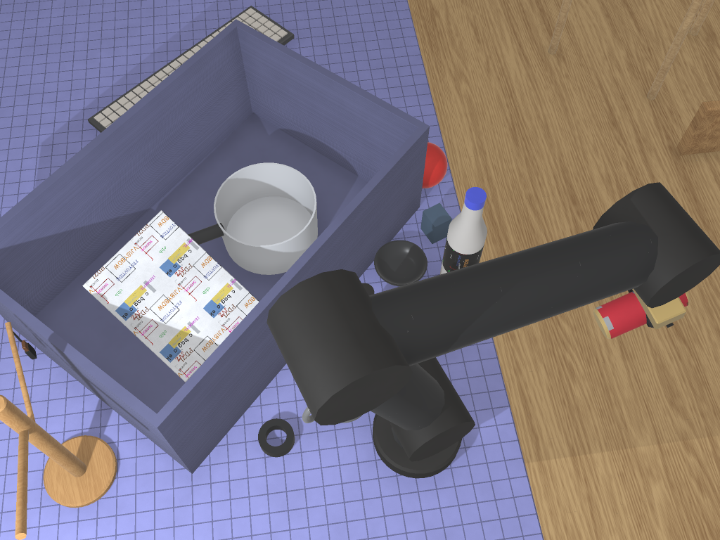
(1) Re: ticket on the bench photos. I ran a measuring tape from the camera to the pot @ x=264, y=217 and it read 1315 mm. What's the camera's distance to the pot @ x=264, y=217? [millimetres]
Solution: 1315 mm
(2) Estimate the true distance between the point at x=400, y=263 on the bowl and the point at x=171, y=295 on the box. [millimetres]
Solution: approx. 400 mm
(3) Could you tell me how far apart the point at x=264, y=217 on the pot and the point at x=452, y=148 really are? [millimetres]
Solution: approx. 1245 mm
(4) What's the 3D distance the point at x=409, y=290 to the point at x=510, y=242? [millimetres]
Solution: approx. 1576 mm
